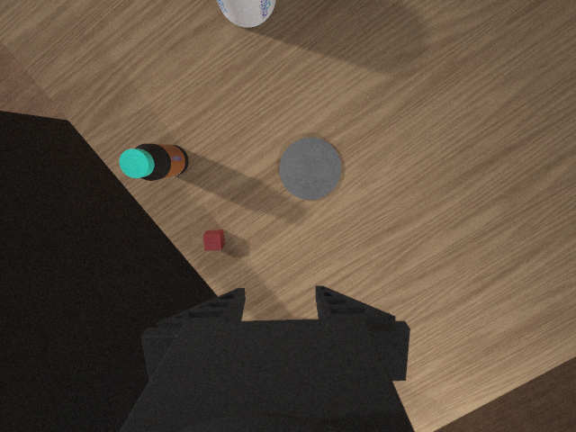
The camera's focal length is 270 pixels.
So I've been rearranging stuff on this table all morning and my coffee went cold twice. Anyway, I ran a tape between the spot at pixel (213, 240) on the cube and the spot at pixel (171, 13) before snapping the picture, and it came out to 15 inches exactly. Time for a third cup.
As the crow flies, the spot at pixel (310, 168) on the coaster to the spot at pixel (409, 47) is 10.3 inches.
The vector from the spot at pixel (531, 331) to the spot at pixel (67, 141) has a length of 58.8 inches.
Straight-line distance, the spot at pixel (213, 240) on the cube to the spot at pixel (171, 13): 15 inches.
